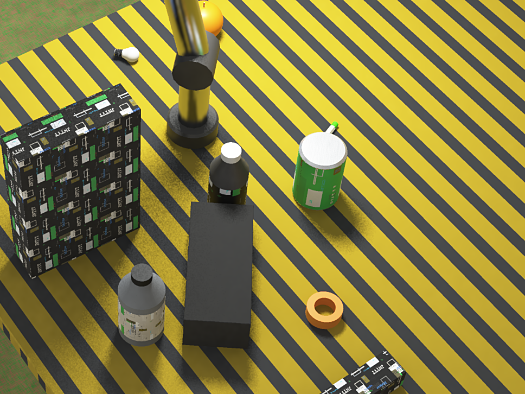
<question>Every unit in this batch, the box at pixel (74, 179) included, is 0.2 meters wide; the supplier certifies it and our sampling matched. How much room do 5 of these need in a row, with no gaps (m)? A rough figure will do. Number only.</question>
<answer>1</answer>
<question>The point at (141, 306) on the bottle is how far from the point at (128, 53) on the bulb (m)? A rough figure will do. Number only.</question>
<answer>0.6</answer>
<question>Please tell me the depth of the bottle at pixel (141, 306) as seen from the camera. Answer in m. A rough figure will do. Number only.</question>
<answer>1.7</answer>
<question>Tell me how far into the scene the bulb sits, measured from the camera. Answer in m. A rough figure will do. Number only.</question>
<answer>2.1</answer>
